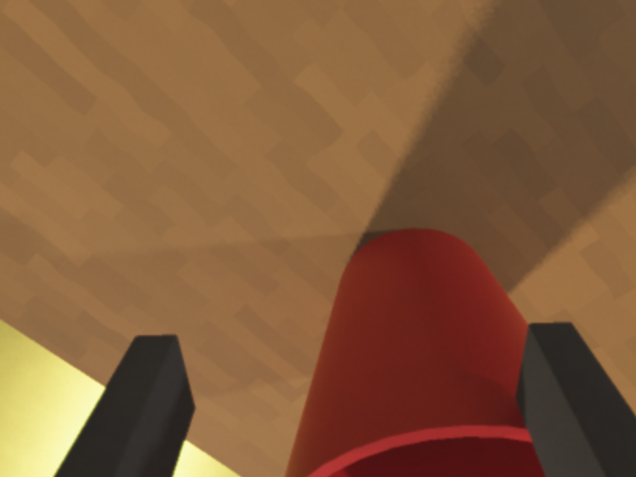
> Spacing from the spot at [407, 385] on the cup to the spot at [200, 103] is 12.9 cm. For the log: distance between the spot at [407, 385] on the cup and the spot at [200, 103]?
12.9 cm
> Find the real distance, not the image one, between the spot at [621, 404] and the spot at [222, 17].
approx. 16.3 cm
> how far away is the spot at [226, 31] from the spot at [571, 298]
approx. 17.8 cm
